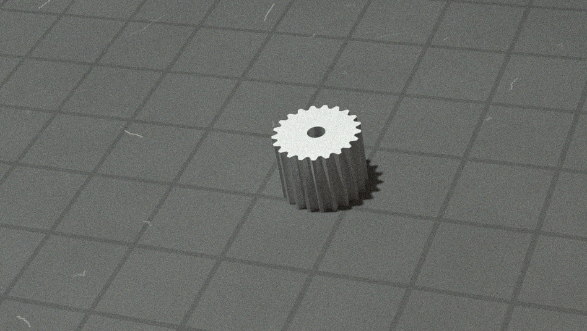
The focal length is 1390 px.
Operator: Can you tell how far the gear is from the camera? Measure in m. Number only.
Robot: 0.431
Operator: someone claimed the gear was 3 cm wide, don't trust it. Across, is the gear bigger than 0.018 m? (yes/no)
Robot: Yes
